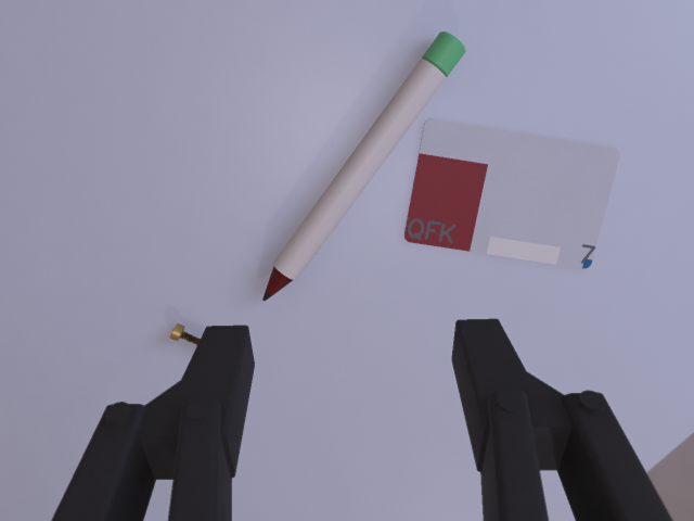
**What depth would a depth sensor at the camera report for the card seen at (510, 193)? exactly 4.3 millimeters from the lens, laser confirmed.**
It looks closer to 242 millimeters, so I'd double-check that 4.3 millimeters.

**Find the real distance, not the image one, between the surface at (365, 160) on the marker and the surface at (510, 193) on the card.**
around 67 millimeters

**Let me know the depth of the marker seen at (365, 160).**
around 226 millimeters

